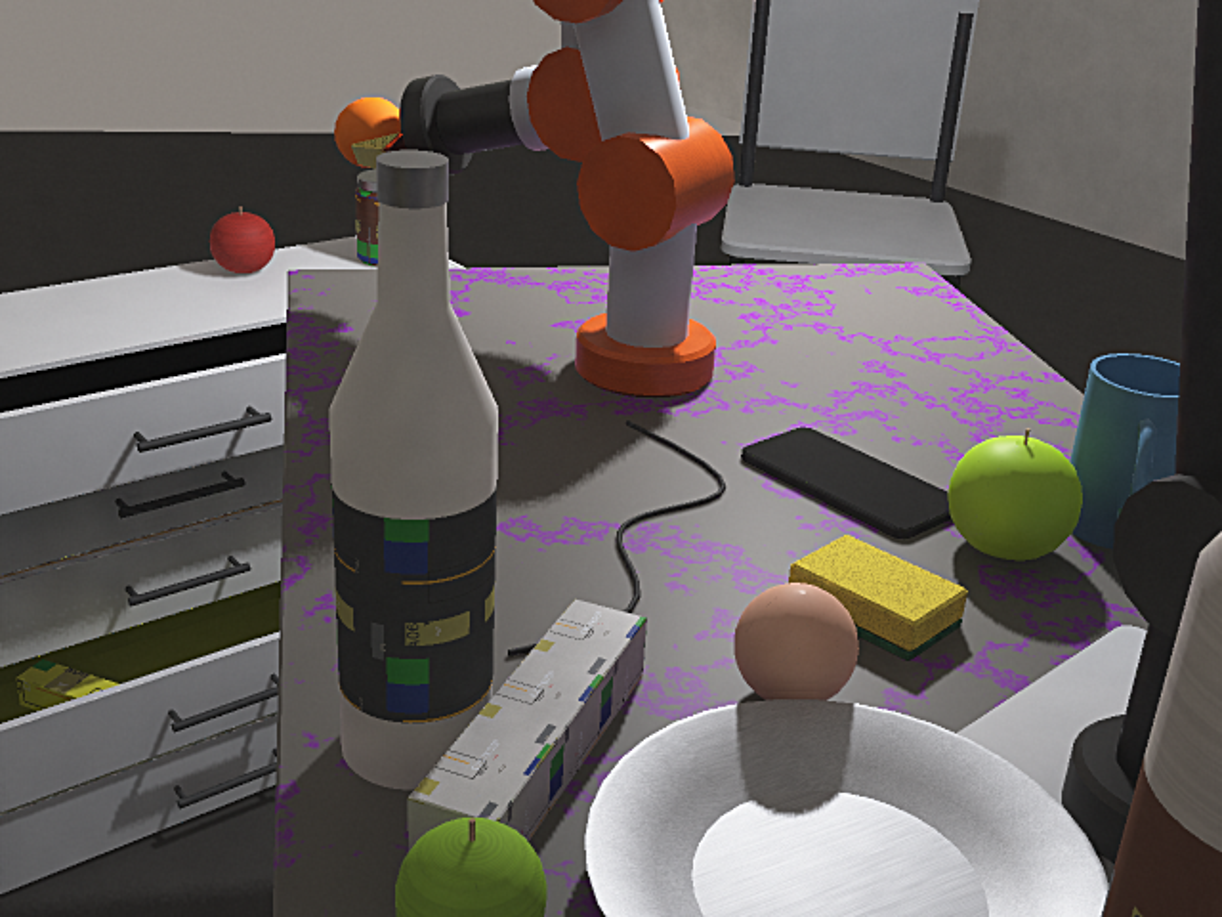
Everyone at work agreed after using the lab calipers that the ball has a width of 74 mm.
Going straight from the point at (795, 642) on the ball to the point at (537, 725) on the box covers 167 mm.
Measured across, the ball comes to 74 mm.
